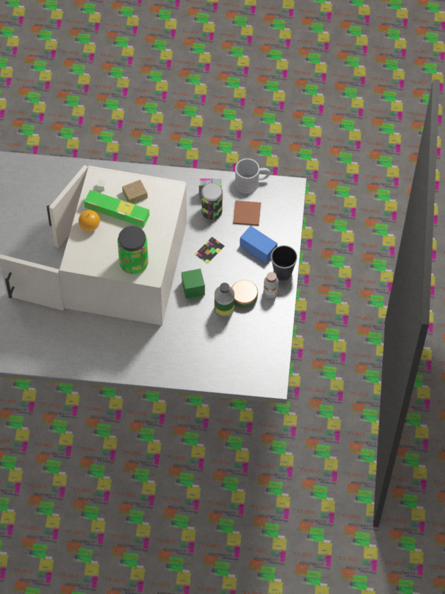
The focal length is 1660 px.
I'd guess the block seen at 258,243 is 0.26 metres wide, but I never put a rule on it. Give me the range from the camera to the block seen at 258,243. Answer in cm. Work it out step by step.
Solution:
Physical size ≈ 6.9 cm
Endpoints: (251, 253), (263, 234)
Apparent size = sqrt((263 - 251)^2 + (253 - 234)^2) = 22 px
Depth = focal length * physical size / apparent size = 1660 * 6.9 / 22 = 520.6 cm
